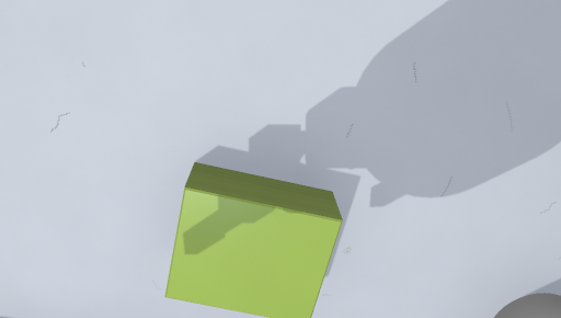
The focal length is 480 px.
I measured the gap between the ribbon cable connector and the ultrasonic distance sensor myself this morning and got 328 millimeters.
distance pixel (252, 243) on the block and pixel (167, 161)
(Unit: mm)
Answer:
58
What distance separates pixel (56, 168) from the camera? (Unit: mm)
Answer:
222
